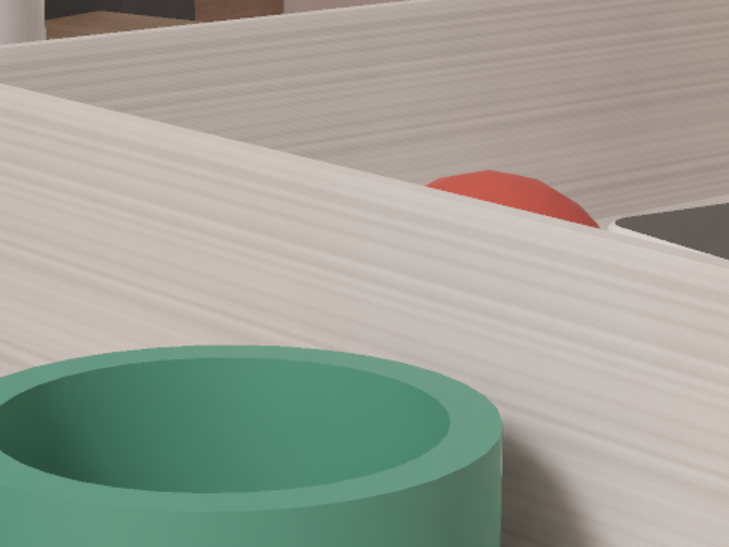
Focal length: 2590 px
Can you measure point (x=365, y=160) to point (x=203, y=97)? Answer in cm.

6

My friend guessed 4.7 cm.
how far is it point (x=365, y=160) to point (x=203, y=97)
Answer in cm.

6

